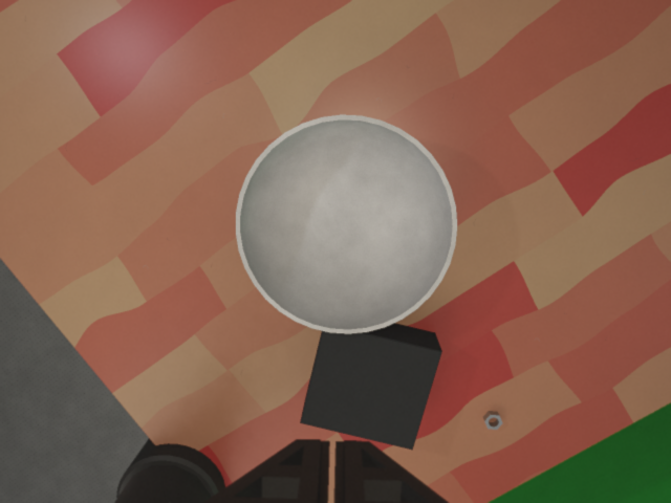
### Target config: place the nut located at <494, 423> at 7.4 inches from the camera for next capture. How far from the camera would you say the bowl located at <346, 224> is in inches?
15.8 inches

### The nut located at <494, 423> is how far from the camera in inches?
17 inches

